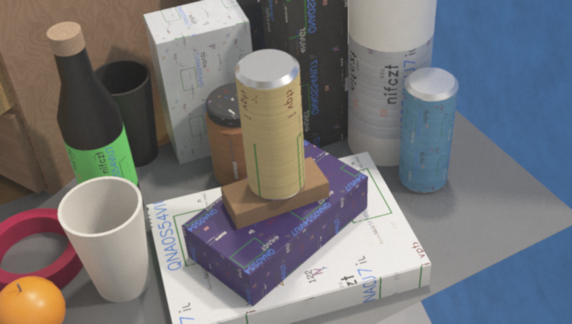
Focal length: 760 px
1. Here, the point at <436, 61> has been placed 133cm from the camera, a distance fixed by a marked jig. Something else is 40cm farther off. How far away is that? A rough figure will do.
173cm
